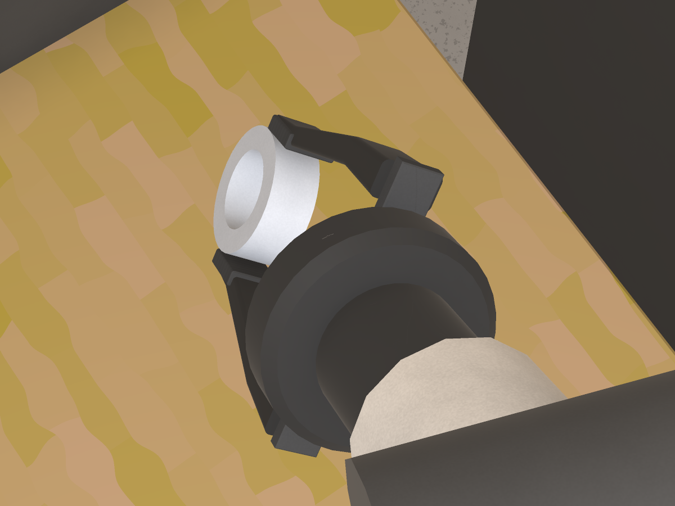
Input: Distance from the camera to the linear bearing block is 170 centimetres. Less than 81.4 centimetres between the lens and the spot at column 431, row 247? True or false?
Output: true
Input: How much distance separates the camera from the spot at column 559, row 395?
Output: approximately 47.5 centimetres
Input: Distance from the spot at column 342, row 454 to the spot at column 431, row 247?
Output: approximately 35.3 centimetres
